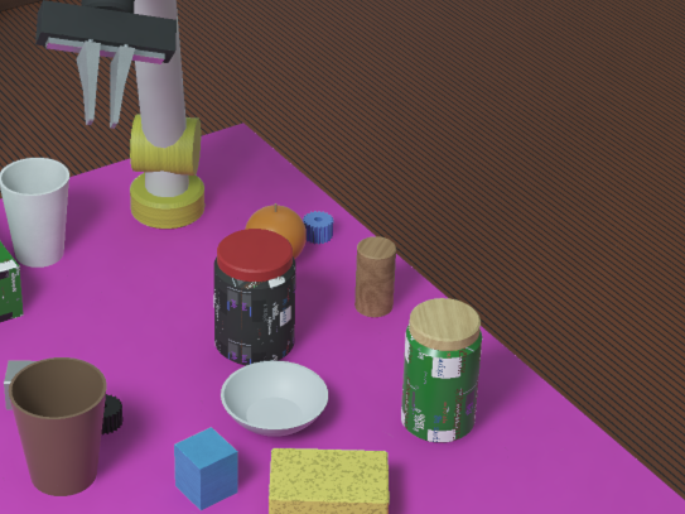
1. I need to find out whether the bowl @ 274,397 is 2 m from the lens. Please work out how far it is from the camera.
1.89 m.
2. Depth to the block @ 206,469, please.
1.73 m.
